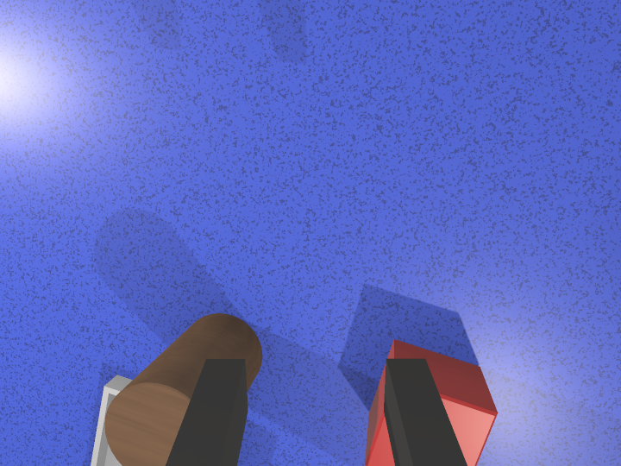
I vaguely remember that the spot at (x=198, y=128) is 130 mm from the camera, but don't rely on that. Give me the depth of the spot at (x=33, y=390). That's 331 mm.
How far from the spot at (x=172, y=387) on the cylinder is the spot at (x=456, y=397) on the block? Around 133 mm.
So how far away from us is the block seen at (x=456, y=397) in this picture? Close to 232 mm.
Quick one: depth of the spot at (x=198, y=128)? Maybe 277 mm.
